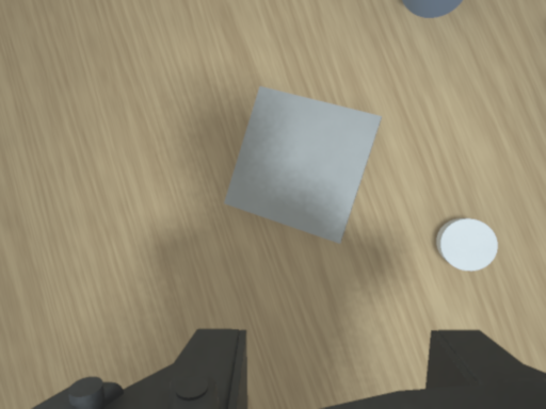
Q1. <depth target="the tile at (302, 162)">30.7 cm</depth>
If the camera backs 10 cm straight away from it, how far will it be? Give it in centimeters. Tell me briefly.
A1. That would be 40.7 cm.

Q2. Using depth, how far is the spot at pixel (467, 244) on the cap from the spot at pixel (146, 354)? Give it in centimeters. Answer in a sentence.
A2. The Euclidean distance from the spot at pixel (467, 244) on the cap to the spot at pixel (146, 354) measures 27.3 cm.

